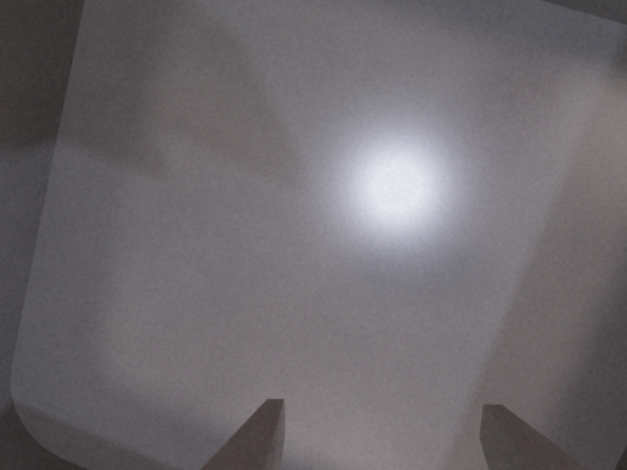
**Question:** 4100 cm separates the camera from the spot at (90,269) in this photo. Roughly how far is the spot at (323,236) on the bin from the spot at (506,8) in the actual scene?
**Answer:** I'd say 9.8 cm.

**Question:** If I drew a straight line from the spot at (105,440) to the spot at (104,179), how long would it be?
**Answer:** It's about 11.2 cm.

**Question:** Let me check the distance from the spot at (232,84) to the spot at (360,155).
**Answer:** That's roughly 5.4 cm.

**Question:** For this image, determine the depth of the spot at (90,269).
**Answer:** About 20.7 cm, going by the photo. Is 4100 cm a typo?

